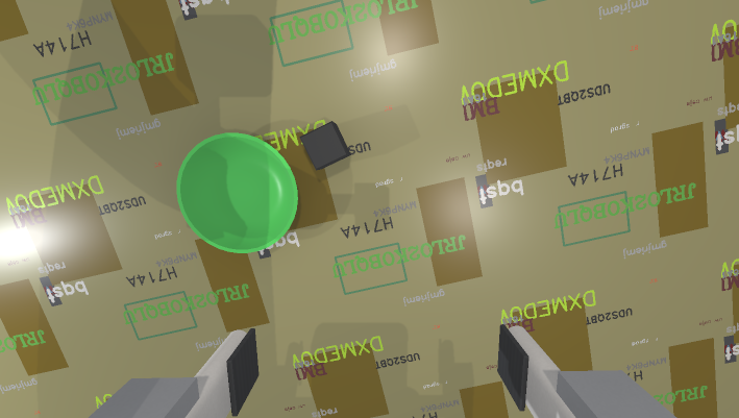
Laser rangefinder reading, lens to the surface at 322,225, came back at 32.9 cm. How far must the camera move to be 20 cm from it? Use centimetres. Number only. 12.9
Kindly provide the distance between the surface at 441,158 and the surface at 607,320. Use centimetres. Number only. 24.6
